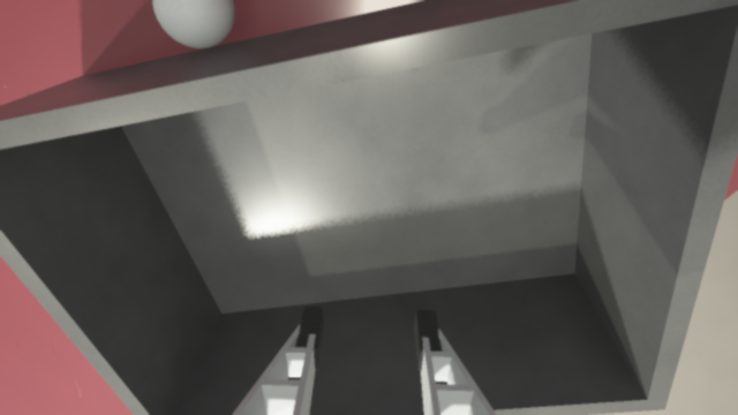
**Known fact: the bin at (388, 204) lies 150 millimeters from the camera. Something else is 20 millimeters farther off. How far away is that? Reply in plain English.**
Going by the figure you gave, it's 170 millimeters.

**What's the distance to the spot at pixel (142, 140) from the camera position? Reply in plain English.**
142 millimeters from the camera.

